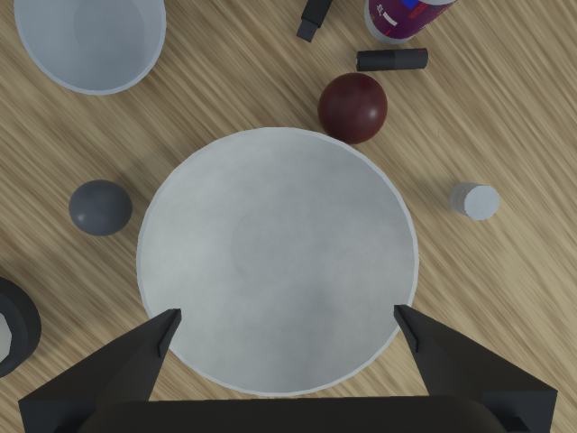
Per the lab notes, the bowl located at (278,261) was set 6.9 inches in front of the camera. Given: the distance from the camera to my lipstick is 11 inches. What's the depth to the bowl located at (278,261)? 6.9 inches.
